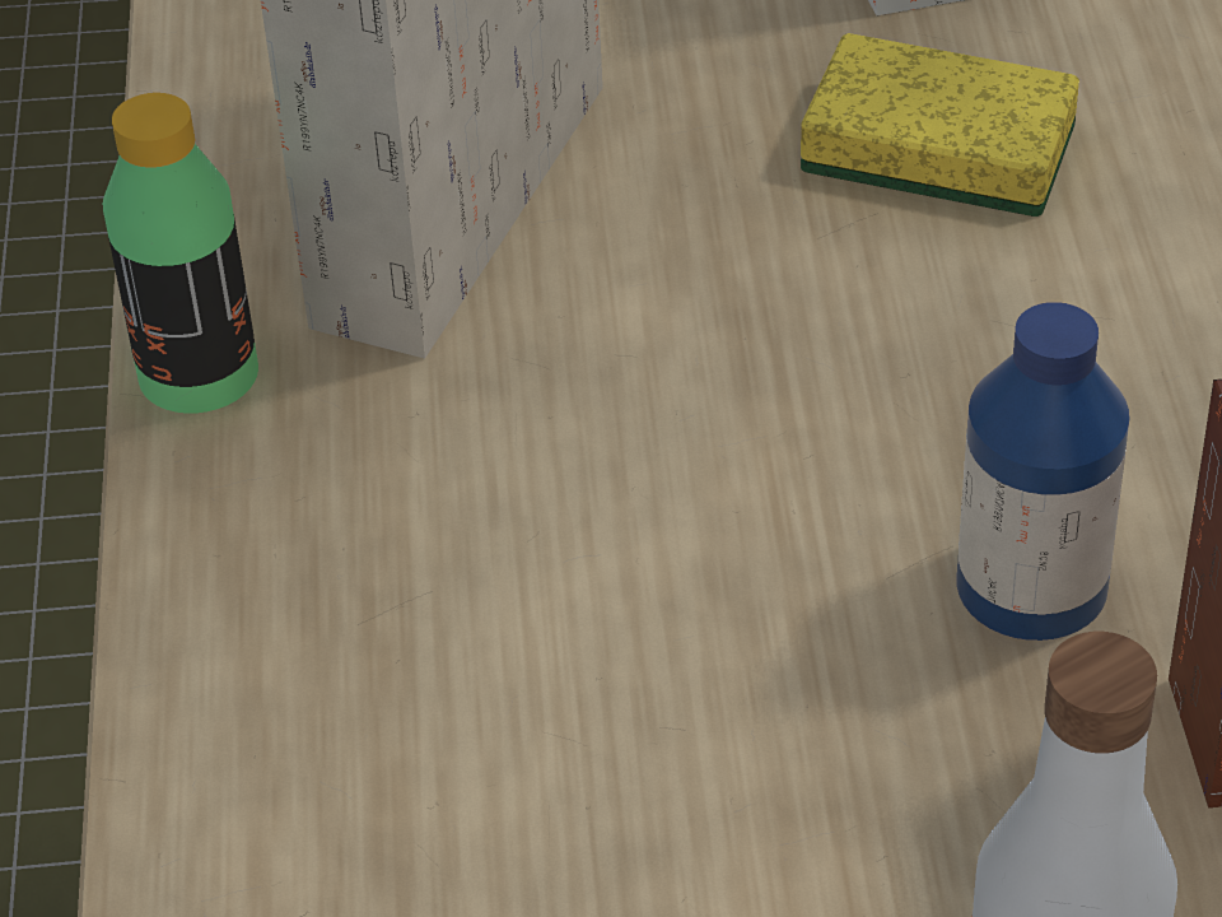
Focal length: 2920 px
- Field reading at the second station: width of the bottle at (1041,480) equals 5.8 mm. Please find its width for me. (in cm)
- That 5.8 mm doesn't fit this picture. I'd estimate 5.8 cm.
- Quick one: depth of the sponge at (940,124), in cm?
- Around 130.1 cm.
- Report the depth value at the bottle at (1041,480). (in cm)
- Around 106 cm.
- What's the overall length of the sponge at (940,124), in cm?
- Around 11.6 cm.
